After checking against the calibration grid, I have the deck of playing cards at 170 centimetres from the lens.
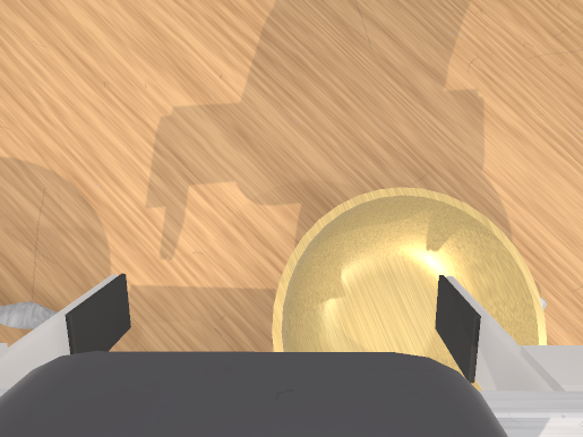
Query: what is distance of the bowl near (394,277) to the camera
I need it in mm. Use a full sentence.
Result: The range from the camera to the bowl near (394,277) is 155 mm.
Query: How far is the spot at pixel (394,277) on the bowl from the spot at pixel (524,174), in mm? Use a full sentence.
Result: In the real scene, the spot at pixel (394,277) on the bowl and the spot at pixel (524,174) are separated by 83 mm, point to point.
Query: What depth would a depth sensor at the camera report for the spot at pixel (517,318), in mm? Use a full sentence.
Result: The spot at pixel (517,318) is at a depth of 135 mm.
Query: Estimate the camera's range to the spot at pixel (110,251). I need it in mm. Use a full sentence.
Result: Measured from the camera, the spot at pixel (110,251) is 154 mm away.
